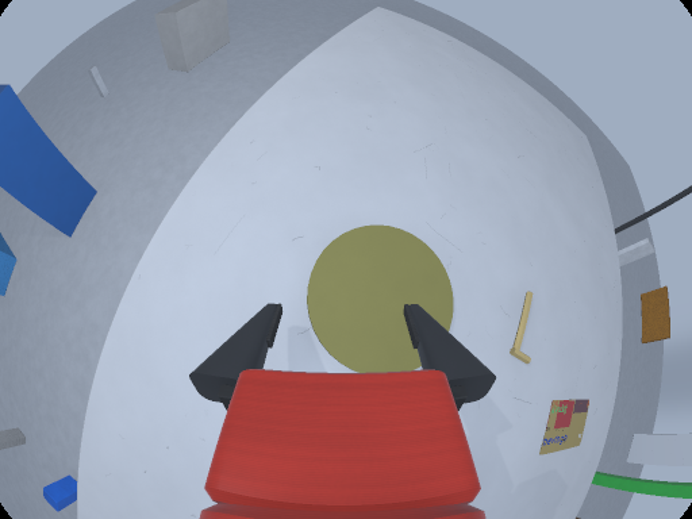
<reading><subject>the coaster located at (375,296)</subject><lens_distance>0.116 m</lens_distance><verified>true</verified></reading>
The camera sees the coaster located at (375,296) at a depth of 0.116 m.
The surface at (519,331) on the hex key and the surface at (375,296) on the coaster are 0.092 m apart.
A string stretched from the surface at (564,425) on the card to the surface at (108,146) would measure 1.35 m.
